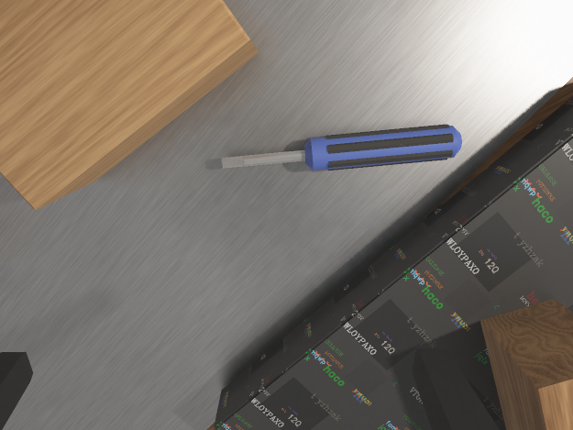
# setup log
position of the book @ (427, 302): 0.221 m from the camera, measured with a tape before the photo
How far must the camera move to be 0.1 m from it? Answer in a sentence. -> That comes to 0.121 m.
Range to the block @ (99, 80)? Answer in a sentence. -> The depth is 0.163 m.
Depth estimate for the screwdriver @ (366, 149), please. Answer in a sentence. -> That's 0.215 m.
